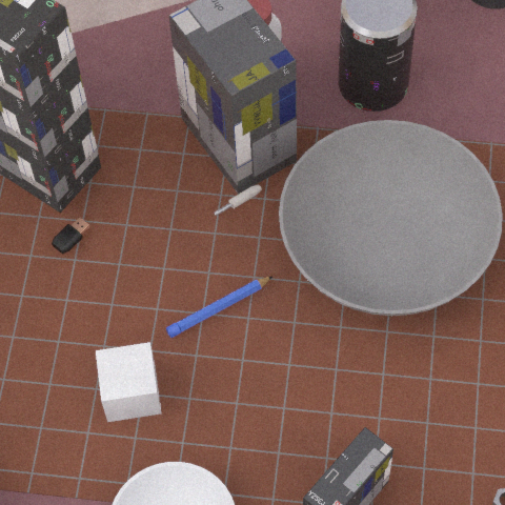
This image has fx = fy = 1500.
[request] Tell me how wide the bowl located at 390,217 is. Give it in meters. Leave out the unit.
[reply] 0.19
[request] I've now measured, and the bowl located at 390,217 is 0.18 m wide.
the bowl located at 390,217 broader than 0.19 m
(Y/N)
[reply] N
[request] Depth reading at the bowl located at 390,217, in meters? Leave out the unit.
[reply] 1.27
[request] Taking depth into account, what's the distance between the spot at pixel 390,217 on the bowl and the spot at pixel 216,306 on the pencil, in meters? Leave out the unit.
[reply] 0.17
